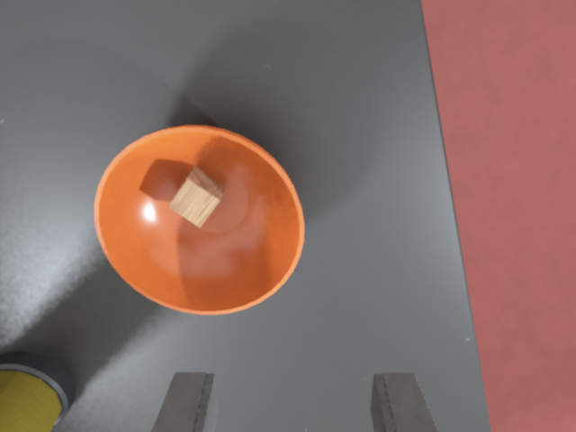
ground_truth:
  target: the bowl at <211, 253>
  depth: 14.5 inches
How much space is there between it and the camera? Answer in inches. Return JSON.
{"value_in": 14.5}
